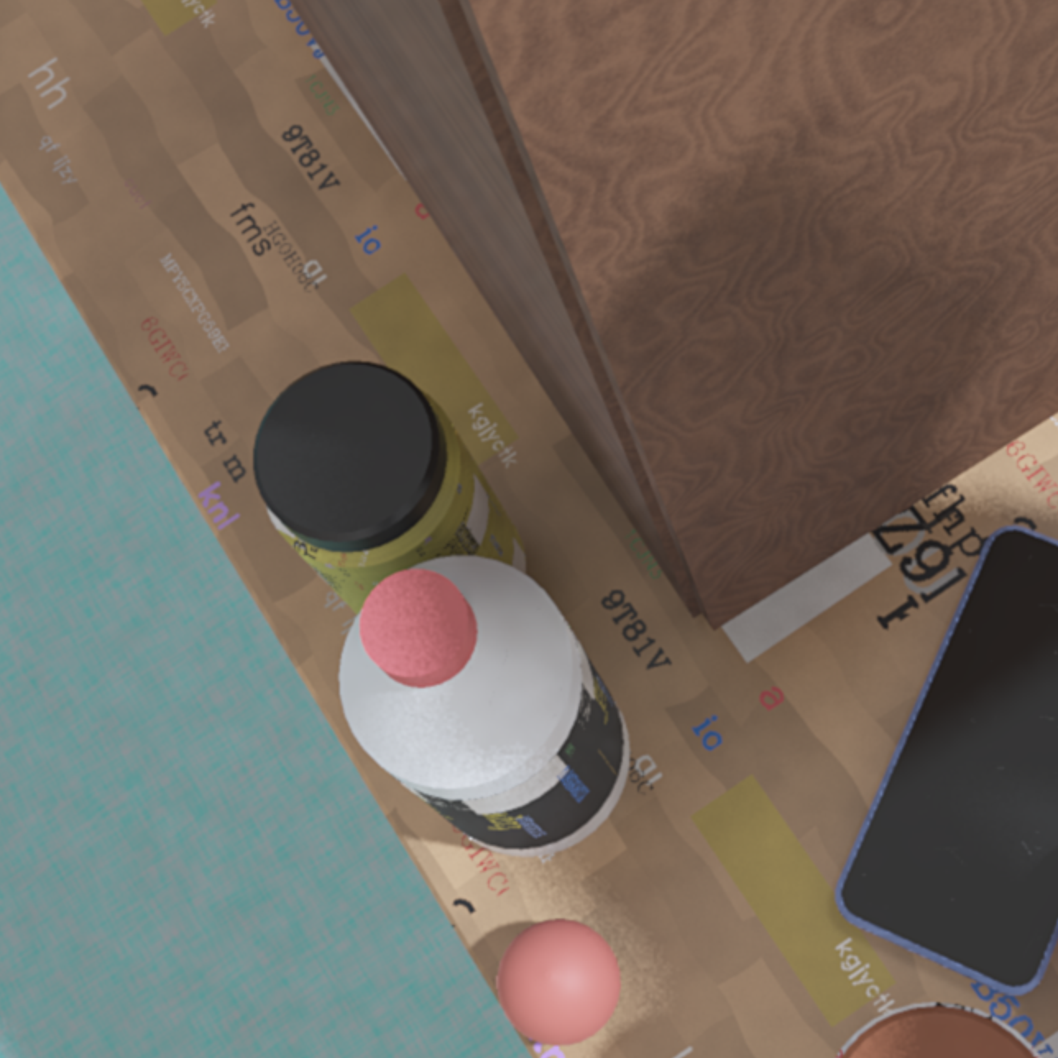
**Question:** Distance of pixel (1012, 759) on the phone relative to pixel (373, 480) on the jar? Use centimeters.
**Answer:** 23.4

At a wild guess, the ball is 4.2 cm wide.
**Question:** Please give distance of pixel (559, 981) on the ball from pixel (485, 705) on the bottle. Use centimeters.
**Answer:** 12.2

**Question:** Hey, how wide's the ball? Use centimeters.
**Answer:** 3.8

